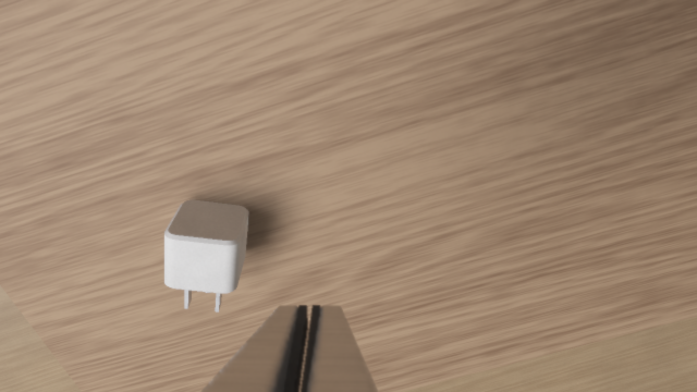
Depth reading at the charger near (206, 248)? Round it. 19 cm
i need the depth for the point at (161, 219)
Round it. 21 cm
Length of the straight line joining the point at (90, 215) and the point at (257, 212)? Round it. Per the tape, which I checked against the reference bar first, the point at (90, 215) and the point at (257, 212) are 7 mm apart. 7 mm can't be right. It looks like about 7 cm.
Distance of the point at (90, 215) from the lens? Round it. 21 cm
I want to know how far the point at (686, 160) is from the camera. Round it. 21 cm
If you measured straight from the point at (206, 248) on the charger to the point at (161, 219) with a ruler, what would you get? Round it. 4 cm
